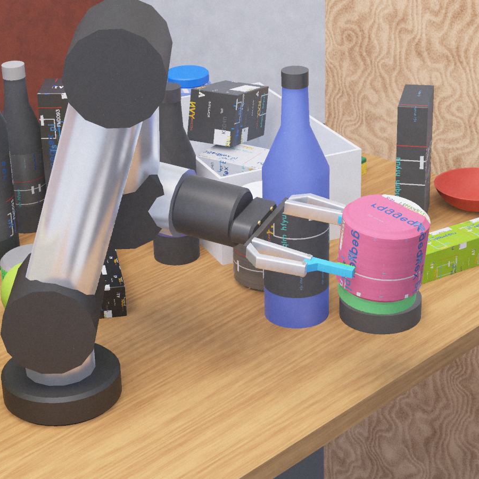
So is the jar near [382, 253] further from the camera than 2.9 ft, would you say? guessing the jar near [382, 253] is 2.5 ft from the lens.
Yes.
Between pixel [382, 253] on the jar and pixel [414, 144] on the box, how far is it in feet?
Roughly 1.5 ft.
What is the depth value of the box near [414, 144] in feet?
Roughly 5.6 ft.
